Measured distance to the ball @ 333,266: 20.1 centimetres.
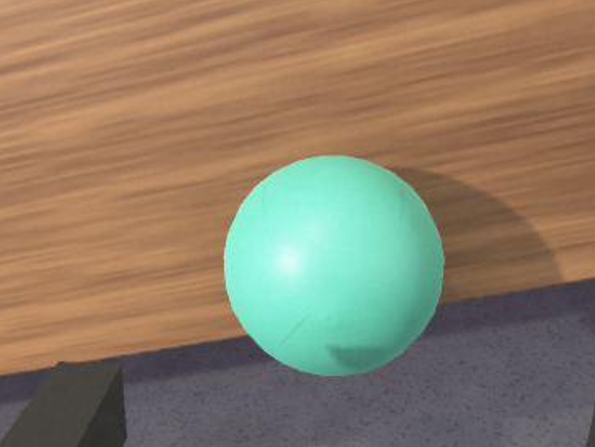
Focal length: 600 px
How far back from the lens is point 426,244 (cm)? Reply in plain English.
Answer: 21.6 centimetres.
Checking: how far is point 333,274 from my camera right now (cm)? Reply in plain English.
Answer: That's 20.1 centimetres.
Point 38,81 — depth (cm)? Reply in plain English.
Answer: Depth: 26.8 centimetres.
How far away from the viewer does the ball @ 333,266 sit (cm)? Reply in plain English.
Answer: The camera is 20.1 centimetres from the ball @ 333,266.
